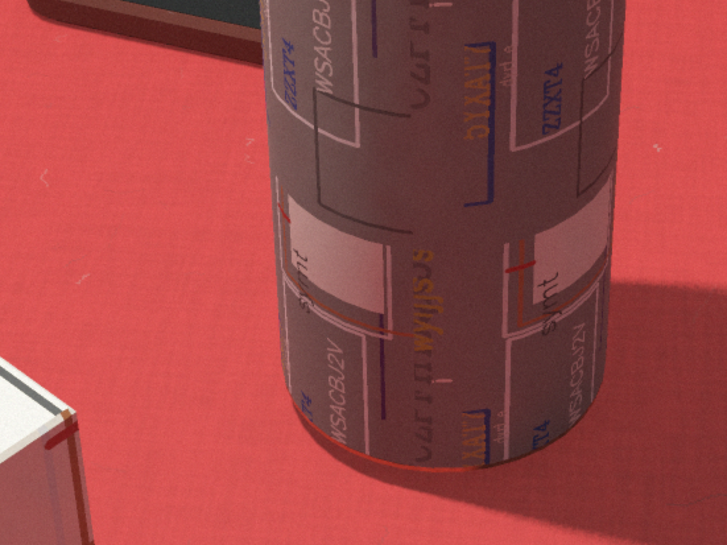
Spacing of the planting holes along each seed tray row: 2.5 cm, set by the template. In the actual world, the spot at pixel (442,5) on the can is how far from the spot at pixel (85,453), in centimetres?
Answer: 11 cm
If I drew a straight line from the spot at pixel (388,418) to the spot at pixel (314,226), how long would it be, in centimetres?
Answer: 4 cm
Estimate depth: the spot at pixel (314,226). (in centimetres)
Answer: 34 cm
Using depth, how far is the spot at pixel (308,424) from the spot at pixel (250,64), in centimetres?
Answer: 10 cm
